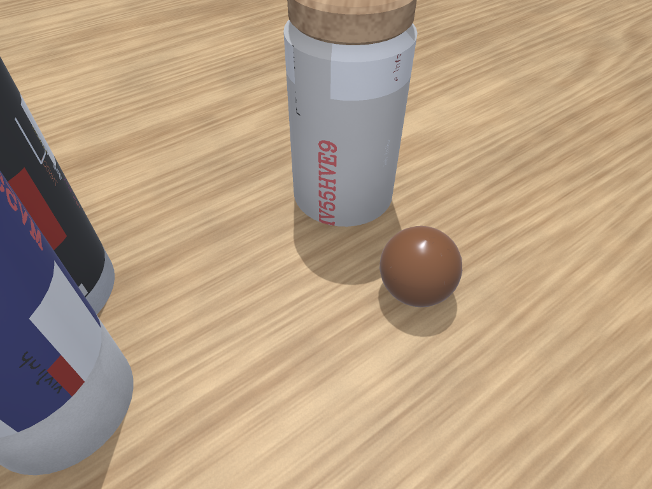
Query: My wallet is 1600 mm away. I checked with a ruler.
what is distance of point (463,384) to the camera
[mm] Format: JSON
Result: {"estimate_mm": 208}
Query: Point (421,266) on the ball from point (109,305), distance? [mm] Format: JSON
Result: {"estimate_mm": 157}
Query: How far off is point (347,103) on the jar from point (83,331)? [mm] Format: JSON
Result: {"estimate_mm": 139}
